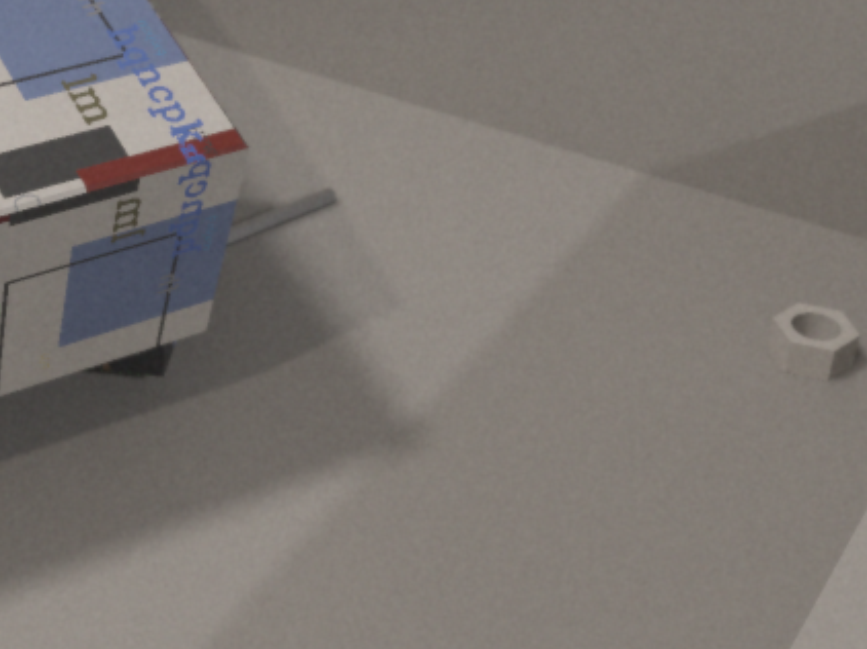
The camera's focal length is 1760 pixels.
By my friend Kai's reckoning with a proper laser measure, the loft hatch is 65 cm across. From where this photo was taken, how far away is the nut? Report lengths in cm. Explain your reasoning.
True size ≈ 1.8 cm
Endpoints: (771, 333), (856, 351)
Size in the image = √((856 − 771)² + (351 − 333)²) = 87 px
Distance = focal length × true size ÷ size in the image = 1760 × 1.8 ÷ 87 = 36.4 cm
